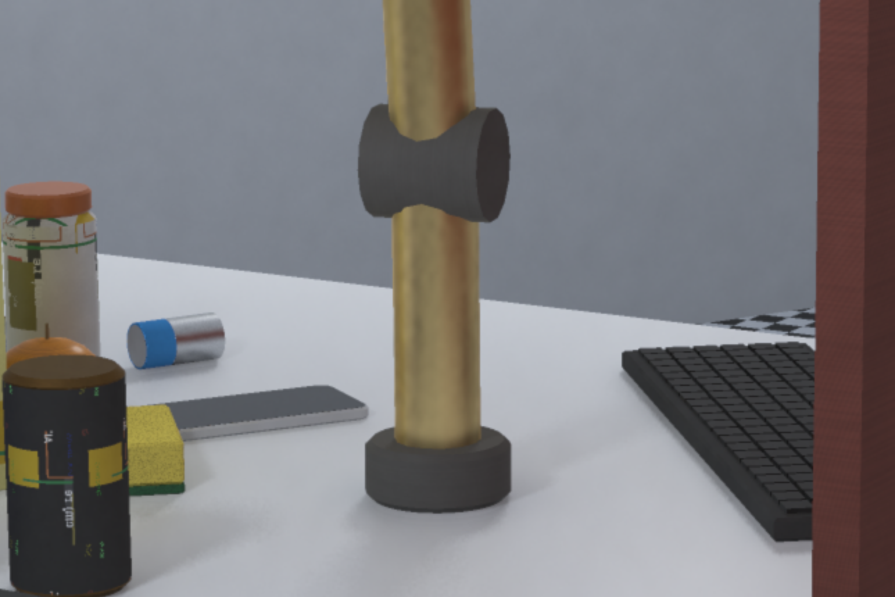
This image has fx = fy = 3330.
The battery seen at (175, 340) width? 0.03 metres.
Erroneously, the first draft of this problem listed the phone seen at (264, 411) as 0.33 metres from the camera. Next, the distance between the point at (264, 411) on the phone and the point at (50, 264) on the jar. 0.17 metres.
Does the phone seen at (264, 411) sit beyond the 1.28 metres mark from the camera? Yes.
